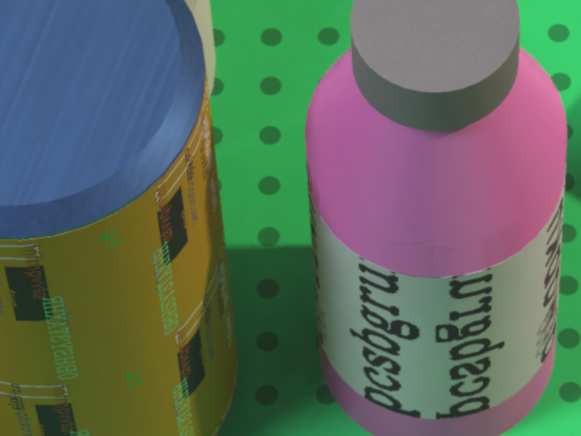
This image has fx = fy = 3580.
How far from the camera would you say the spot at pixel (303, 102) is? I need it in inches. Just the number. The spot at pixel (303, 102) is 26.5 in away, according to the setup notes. 26.5
